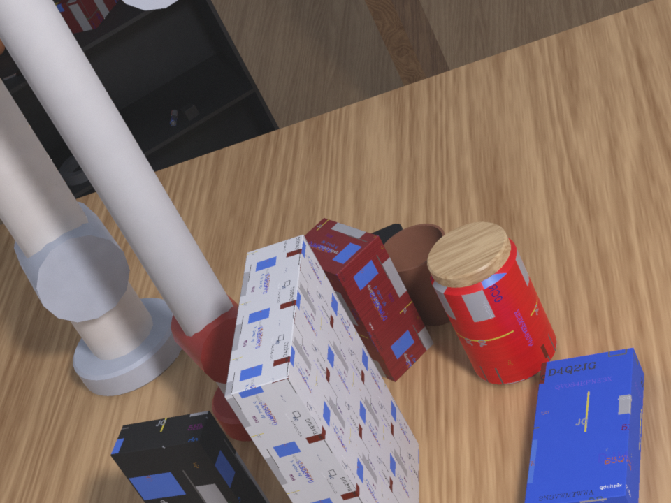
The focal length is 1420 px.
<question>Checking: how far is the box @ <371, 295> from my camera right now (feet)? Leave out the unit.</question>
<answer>4.7</answer>
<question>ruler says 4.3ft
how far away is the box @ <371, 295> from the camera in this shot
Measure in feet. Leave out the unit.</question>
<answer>4.3</answer>
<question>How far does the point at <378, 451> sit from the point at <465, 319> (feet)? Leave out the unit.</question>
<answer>0.5</answer>
